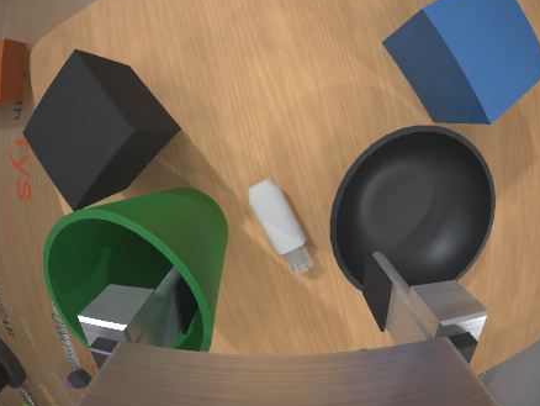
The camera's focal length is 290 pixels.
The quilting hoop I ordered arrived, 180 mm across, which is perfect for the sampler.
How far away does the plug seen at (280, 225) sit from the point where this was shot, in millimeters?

about 149 mm

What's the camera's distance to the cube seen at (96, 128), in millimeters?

about 102 mm

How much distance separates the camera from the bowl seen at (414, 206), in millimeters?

about 150 mm

